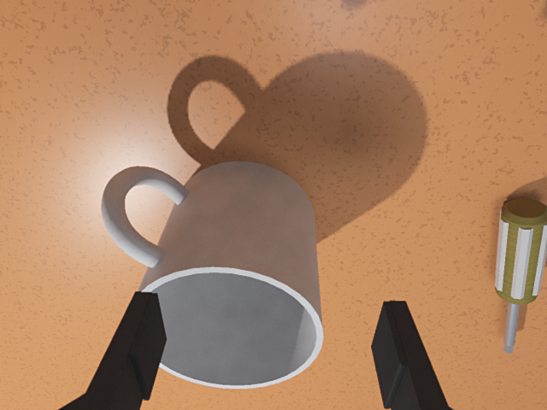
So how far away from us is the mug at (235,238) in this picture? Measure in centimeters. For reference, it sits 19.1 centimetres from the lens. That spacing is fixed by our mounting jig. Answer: 19.1
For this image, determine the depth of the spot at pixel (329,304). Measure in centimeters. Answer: 33.1
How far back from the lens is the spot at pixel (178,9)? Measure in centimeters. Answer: 20.2
